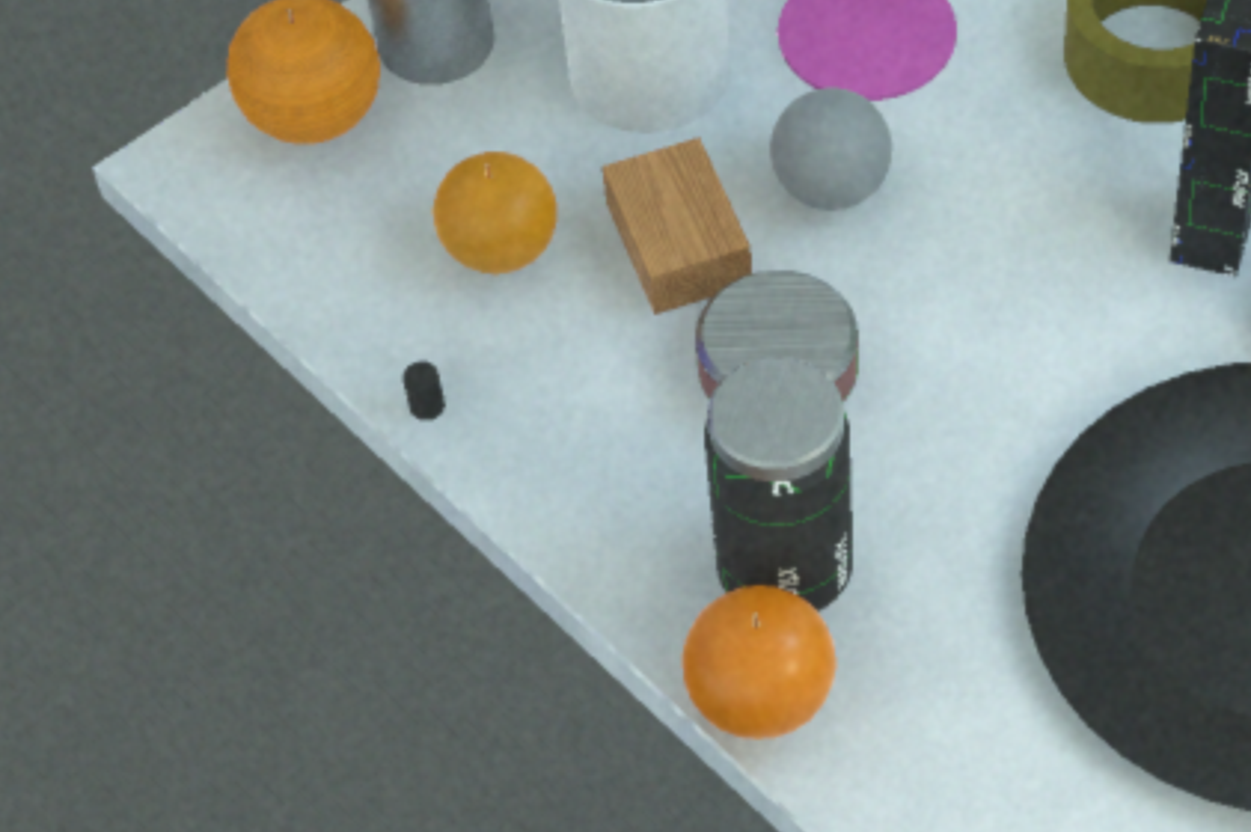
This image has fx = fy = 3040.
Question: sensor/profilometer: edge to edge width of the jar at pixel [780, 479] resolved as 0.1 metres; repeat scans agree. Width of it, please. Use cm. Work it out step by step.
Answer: Actual size = 10.0 cm (from the question)
No estimate is needed, so the answer is 10.0 cm.
